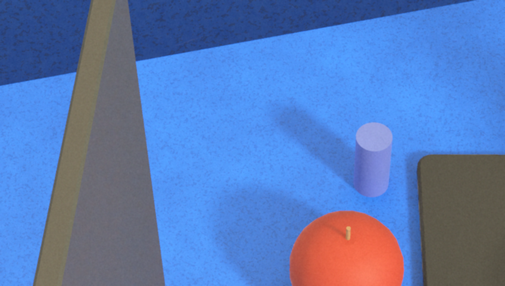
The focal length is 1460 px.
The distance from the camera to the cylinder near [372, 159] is 88.3 cm.
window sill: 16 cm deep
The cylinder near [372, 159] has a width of 2.1 cm.
